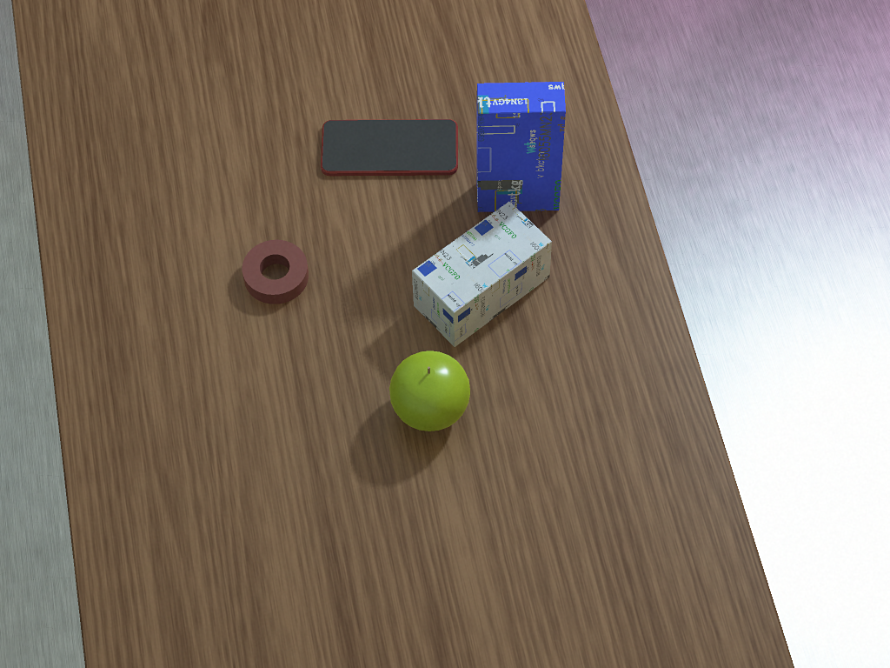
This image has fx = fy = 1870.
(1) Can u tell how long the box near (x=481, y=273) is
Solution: Estimated 0.15 m.
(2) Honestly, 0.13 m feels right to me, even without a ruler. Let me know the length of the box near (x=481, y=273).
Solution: close to 0.15 m
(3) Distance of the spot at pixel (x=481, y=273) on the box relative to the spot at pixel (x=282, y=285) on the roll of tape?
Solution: Roughly 0.22 m.
